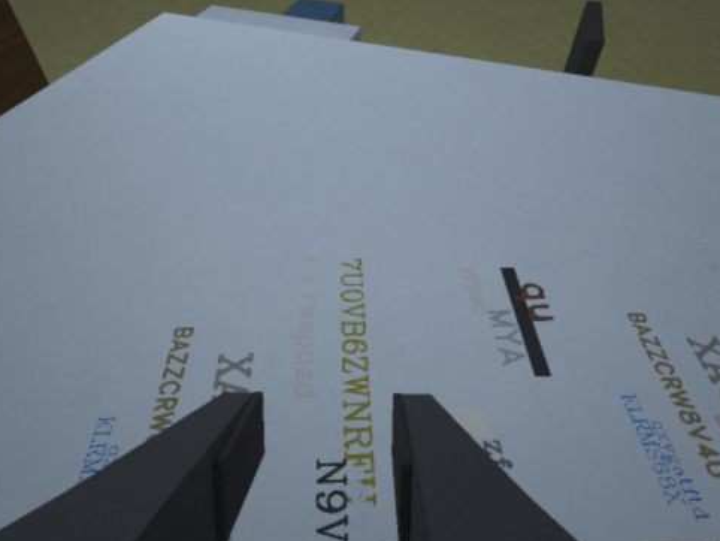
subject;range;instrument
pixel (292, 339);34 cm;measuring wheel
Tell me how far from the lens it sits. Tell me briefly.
34 cm from the camera.
